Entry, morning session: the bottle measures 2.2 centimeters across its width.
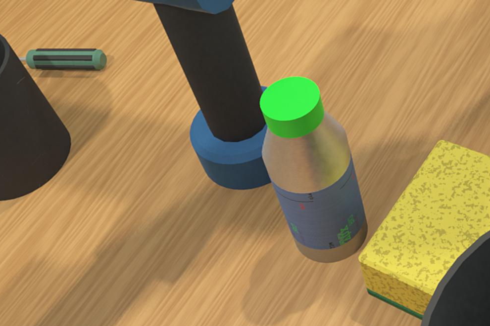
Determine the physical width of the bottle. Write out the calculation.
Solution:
Physical size = 2.2 cm, as given
Answer: 2.2 cm
